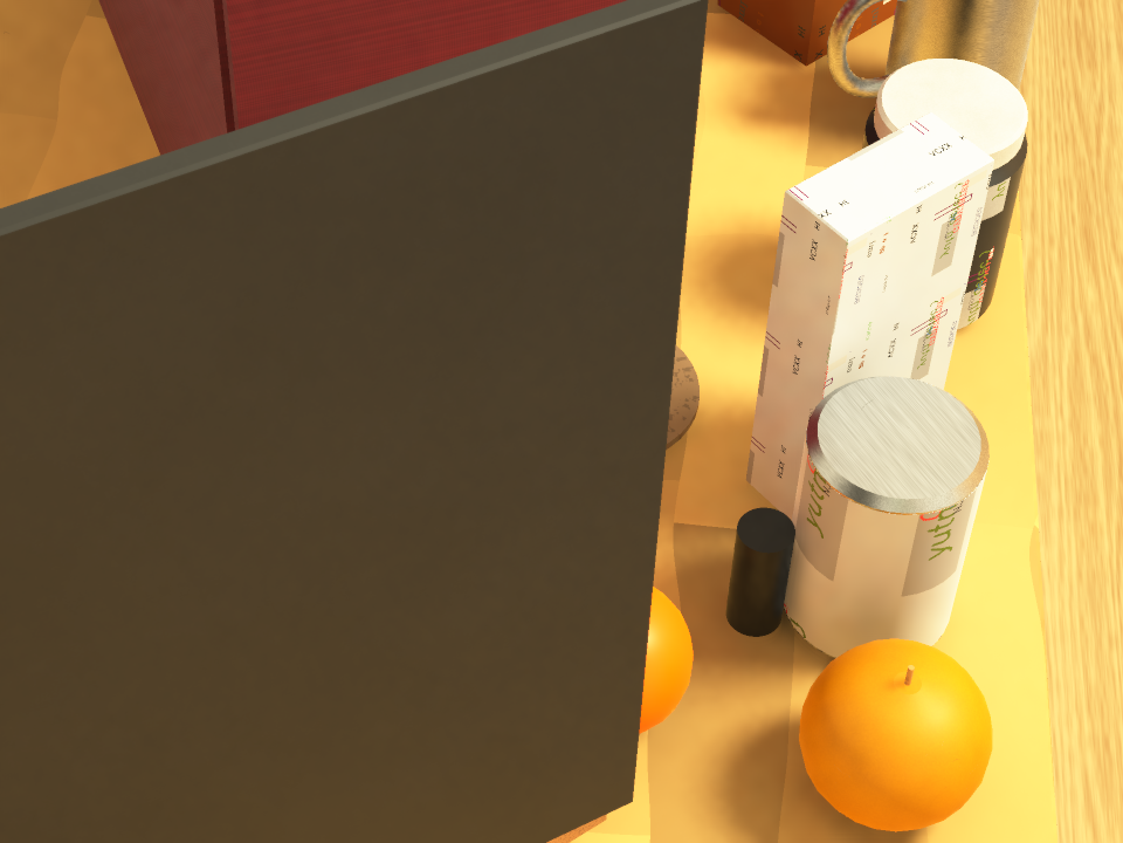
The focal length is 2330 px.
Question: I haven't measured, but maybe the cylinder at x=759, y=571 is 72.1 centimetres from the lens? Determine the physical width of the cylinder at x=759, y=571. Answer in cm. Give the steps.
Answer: Depth ≈ 97.9 cm
Edges: (731, 567), (787, 576)
Apparent size = √((787 - 731)² + (576 - 567)²) = 57 px
True size = depth × apparent size / focal length = 97.9 × 57 / 2330 = 2.4 cm
